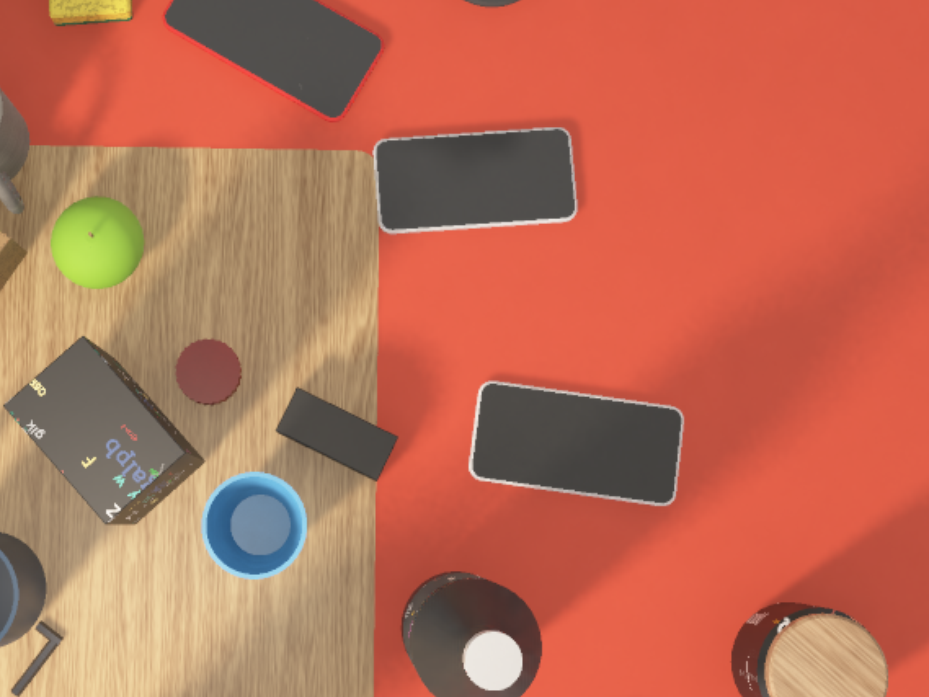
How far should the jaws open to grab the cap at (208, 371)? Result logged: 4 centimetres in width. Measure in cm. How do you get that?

True span: about 4.0 cm (your figure)
So the width is 4.0 cm.
